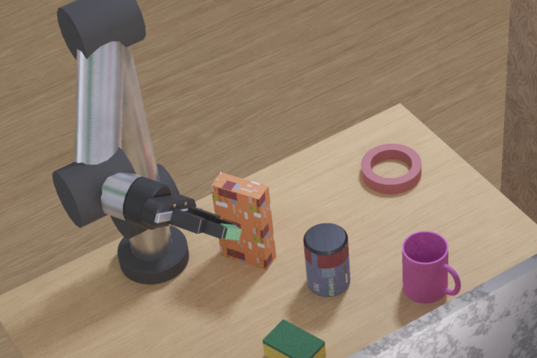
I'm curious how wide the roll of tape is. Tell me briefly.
The width of the roll of tape is 0.4 feet.
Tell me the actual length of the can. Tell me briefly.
The overall length of the can works out to 0.4 feet.
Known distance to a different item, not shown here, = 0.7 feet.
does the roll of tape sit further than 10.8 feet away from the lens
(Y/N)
N
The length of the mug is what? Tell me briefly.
Along its longest axis, the mug measures 0.4 feet.
